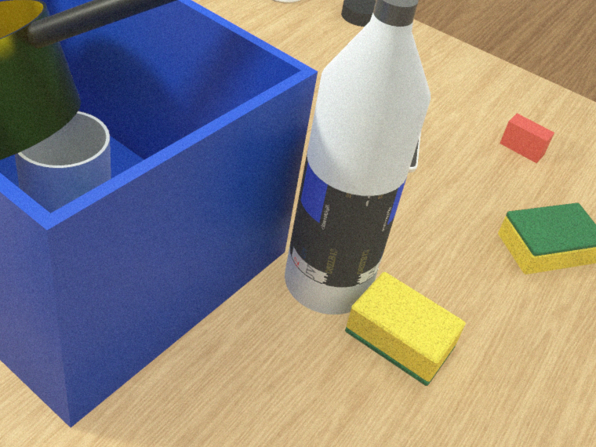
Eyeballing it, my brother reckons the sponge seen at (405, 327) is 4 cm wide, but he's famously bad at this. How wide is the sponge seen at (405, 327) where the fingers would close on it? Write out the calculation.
Distance ≈ 64.6 cm
Endpoints: (360, 296), (448, 355)
Size in the image = √((448 − 360)² + (355 − 296)²) = 106 px
Focal length ≈ 730 px
Physical size = distance × size in the image / focal length = 64.6 × 106 / 730 = 9.4 cm
